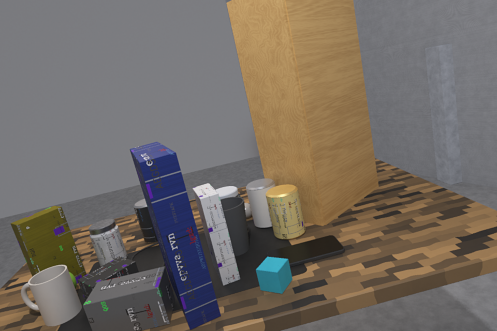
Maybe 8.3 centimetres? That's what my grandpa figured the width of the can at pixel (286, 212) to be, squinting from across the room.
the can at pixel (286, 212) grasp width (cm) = 7.2
